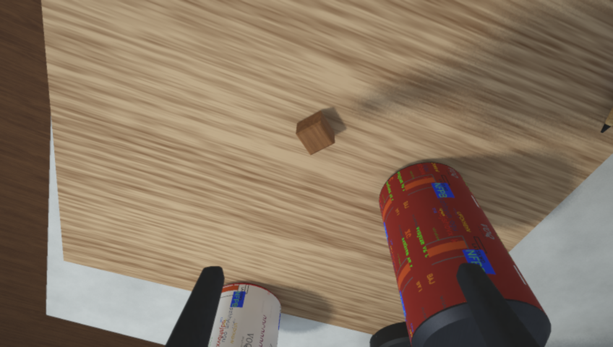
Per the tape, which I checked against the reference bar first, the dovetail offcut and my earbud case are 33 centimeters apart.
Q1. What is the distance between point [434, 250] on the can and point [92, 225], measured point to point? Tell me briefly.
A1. Approximately 28.3 centimeters.

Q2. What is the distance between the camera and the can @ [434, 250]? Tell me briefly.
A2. Around 17.9 centimeters.

